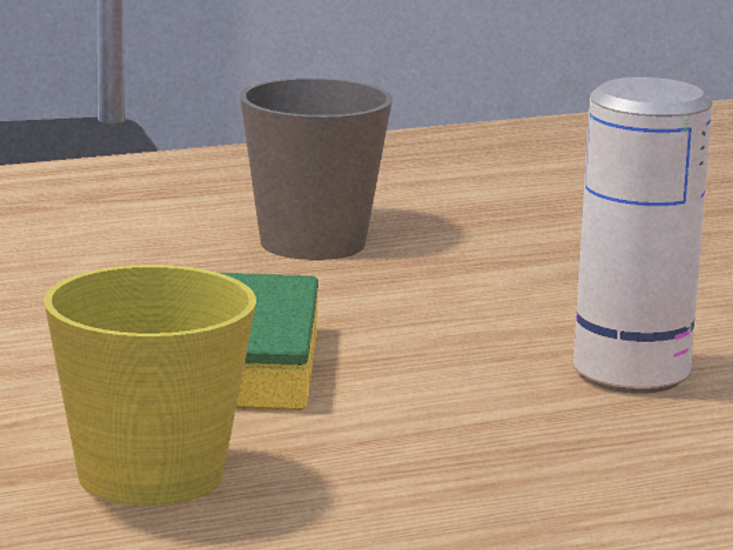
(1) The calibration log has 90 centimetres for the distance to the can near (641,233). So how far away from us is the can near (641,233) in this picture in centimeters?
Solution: 90
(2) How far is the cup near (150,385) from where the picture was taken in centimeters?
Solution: 78.8
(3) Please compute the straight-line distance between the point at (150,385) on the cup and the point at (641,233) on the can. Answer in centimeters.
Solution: 21.7
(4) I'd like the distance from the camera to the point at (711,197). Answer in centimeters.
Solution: 117.9
